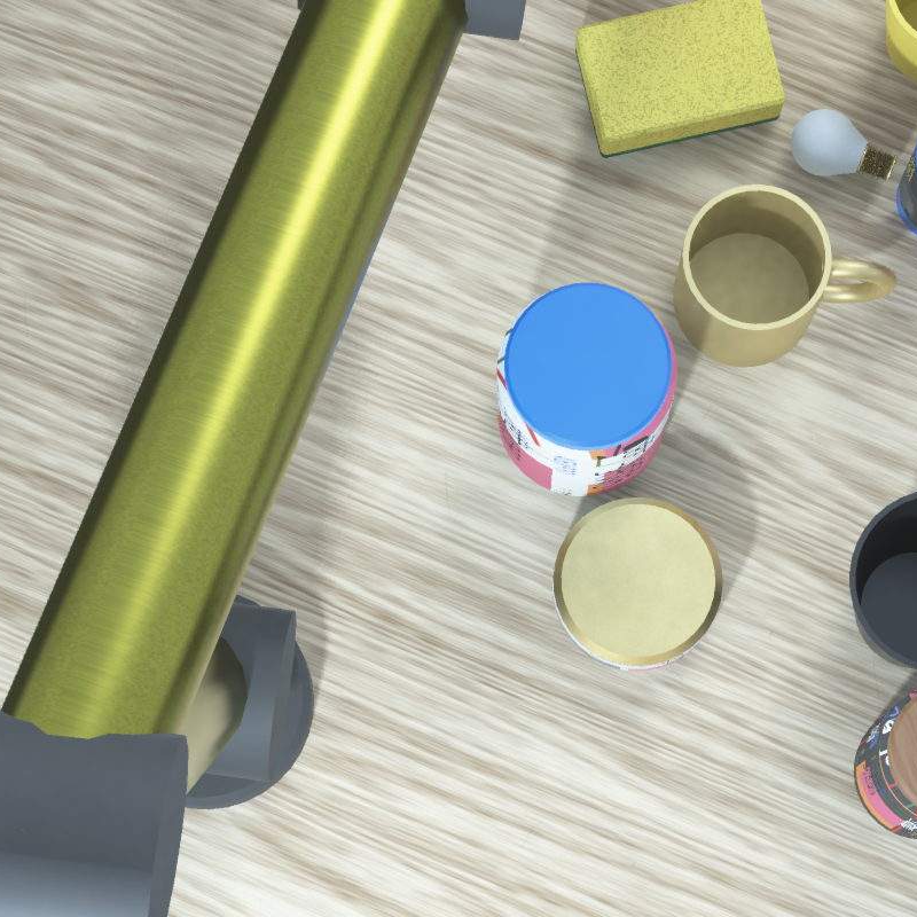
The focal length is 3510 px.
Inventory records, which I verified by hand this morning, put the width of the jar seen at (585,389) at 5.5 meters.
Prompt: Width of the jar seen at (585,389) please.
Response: That 5.5 meters doesn't fit this picture. I'd estimate 0.08 meters.

